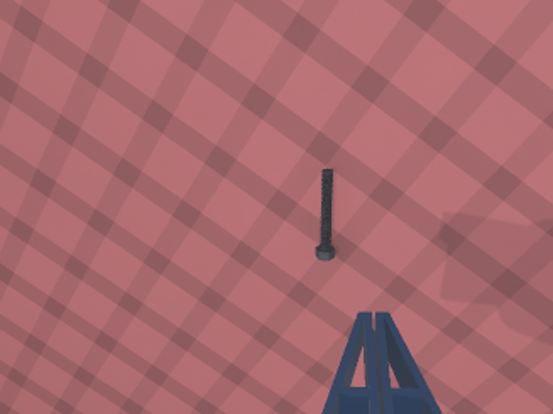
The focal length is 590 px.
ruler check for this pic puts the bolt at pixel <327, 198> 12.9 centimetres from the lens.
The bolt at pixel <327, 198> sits 12.9 centimetres from the camera.
